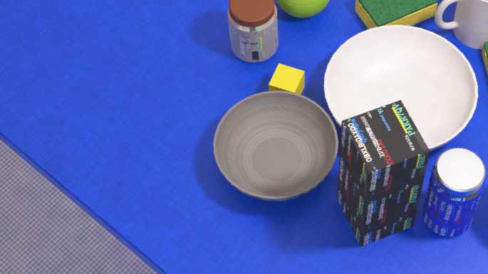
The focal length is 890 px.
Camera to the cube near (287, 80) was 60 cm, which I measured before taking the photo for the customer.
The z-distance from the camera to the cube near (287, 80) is 60 cm.
